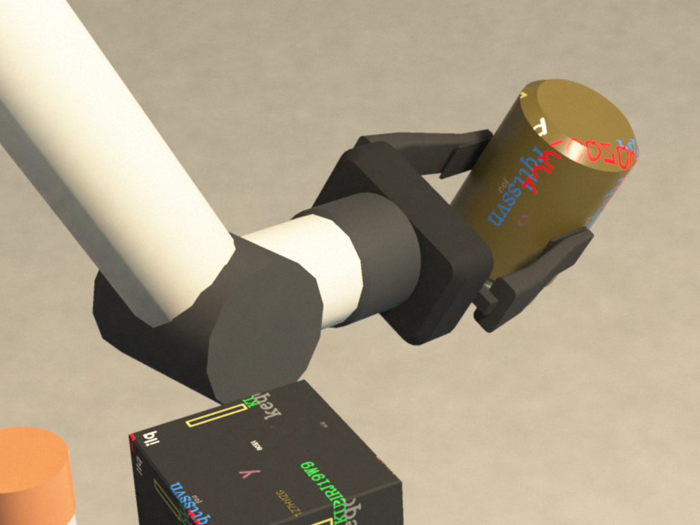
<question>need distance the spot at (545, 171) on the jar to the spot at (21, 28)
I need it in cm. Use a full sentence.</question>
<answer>The straight-line distance between the spot at (545, 171) on the jar and the spot at (21, 28) is 33.3 centimetres.</answer>
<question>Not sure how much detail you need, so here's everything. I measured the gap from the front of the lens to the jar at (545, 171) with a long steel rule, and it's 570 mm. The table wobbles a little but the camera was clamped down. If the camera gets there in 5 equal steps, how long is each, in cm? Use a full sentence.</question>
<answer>That comes to 11.4 centimetres.</answer>
